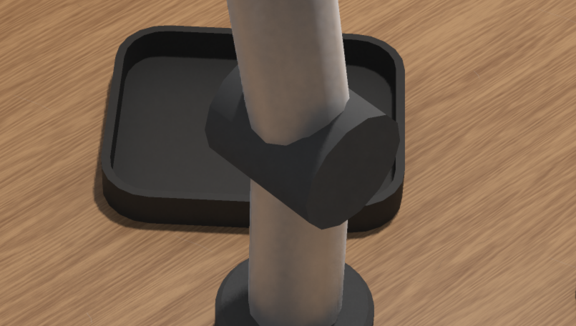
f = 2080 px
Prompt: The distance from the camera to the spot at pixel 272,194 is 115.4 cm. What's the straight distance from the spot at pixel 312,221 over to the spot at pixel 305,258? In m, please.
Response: 0.06m.

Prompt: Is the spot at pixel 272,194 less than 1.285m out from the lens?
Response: Yes.

